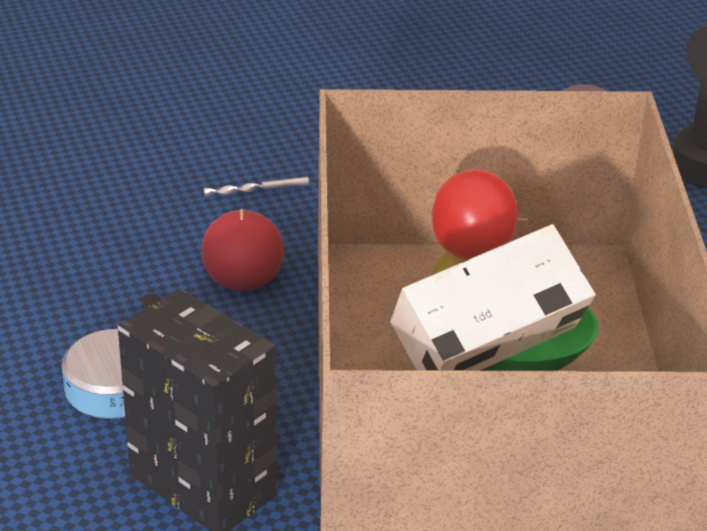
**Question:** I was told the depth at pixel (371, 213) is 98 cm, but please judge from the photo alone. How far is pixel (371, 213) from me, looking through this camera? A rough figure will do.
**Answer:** About 151 cm.

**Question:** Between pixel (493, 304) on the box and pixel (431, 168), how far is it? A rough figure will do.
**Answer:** Close to 32 cm.

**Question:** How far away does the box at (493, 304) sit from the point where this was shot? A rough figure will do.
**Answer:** Estimated at 118 cm.

